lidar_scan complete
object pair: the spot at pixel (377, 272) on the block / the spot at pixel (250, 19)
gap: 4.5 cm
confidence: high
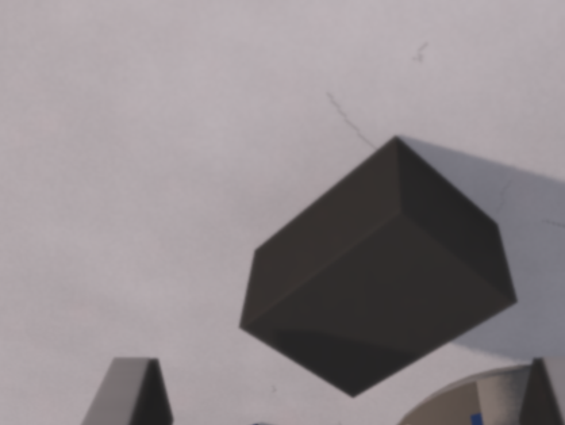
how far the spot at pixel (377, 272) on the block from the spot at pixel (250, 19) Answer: 4.5 cm.
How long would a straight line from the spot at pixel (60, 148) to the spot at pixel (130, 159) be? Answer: Roughly 1.3 cm.
